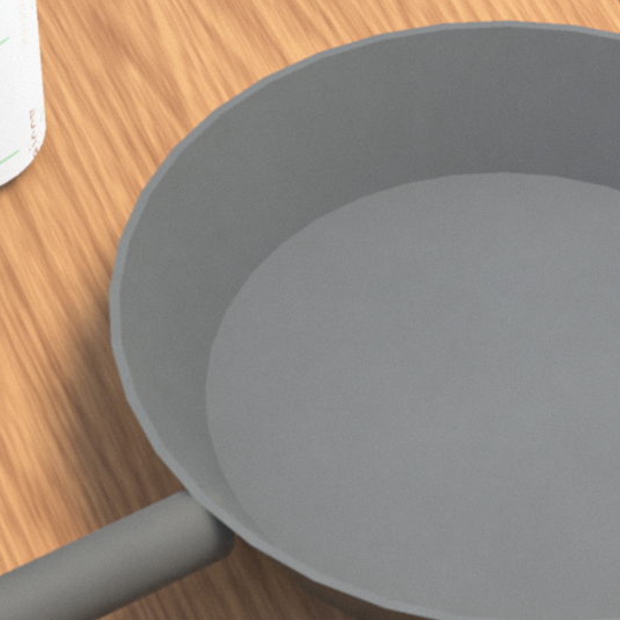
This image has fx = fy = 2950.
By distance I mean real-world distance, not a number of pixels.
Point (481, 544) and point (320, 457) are 5.6 centimetres apart.
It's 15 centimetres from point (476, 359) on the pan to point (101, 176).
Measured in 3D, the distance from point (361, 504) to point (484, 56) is 17.2 centimetres.
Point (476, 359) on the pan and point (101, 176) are 15 centimetres apart.
